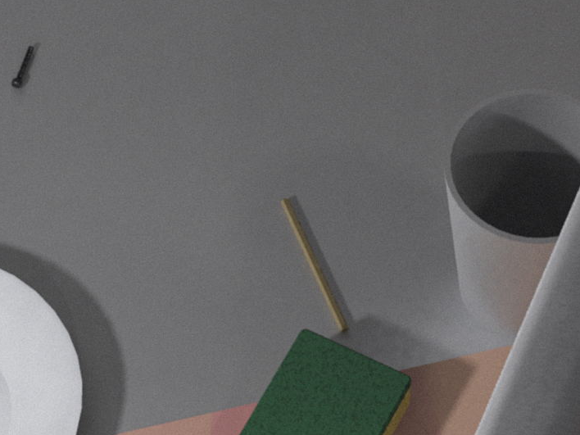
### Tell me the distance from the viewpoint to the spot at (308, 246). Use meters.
1.35 metres

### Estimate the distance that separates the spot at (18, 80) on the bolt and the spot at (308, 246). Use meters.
0.18 metres

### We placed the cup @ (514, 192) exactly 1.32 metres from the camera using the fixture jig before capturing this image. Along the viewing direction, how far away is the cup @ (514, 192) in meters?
1.32 metres

